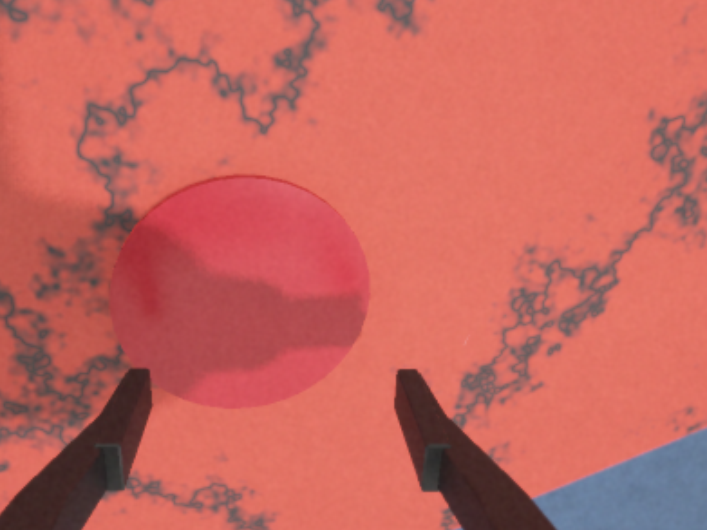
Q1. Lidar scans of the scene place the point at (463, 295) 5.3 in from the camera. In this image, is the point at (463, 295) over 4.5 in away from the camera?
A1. Yes.

